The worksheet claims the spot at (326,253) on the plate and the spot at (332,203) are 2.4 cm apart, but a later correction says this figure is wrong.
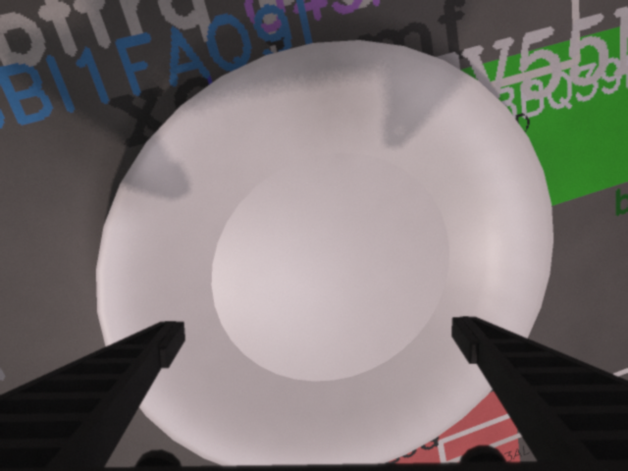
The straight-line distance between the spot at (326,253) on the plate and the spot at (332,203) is 2.1 cm.
